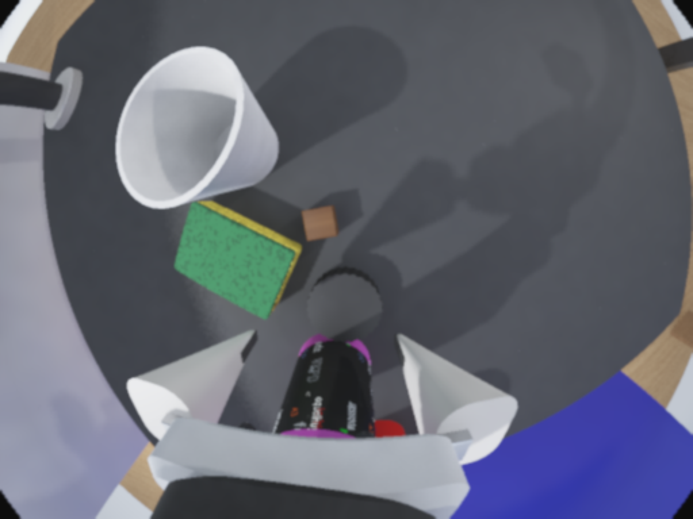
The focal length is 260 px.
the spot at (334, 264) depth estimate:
0.192 m.
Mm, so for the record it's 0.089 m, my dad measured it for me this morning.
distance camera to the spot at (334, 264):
0.089 m.
